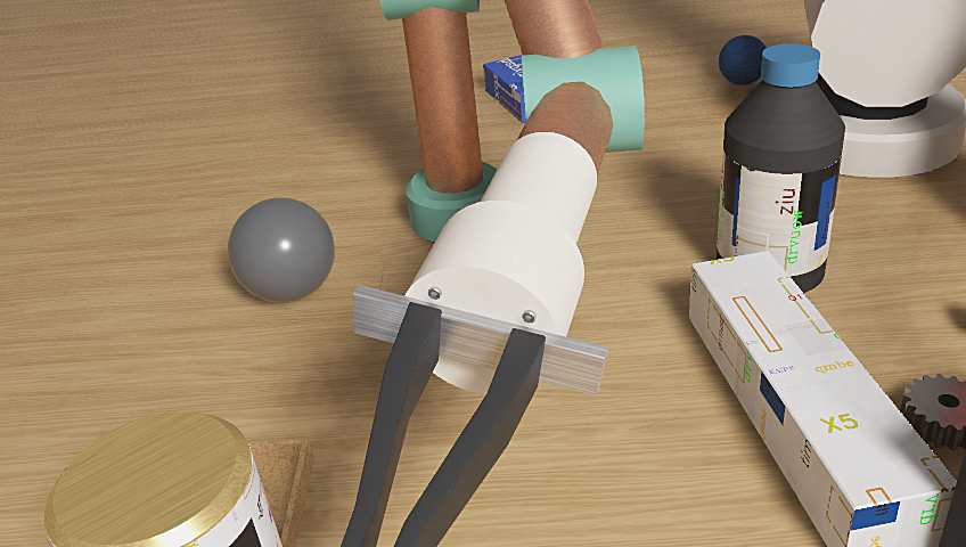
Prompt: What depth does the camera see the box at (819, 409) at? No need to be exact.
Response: Approx. 16 in.

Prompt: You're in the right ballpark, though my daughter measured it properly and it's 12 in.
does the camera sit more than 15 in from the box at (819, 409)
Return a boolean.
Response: False

